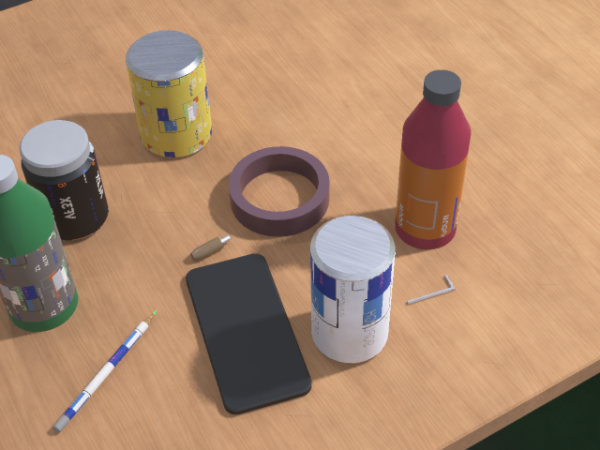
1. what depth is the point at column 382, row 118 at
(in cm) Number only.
103.5
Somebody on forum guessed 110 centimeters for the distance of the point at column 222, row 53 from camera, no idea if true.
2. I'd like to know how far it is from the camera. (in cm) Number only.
110.9
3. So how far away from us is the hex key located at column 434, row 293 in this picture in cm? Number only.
88.1
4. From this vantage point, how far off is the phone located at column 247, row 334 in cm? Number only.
85
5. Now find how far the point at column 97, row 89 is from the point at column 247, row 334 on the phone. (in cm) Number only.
37.3
